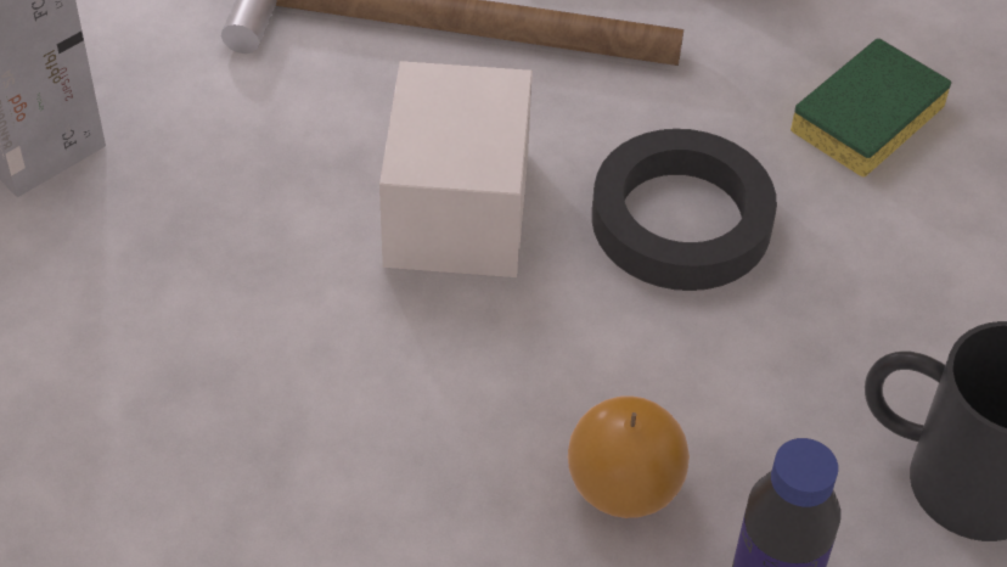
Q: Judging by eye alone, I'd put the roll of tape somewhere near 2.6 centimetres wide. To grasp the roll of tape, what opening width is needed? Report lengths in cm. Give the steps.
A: Distance from the camera ≈ 108.5 cm
Edge pixels: (594, 191), (771, 227)
Size in pixels = sqrt((771 - 594)^2 + (227 - 191)^2) = 181 px
Focal length ≈ 1780 px
True size = distance from the camera * size in pixels / focal length = 108.5 * 181 / 1780 = 11.0 cm
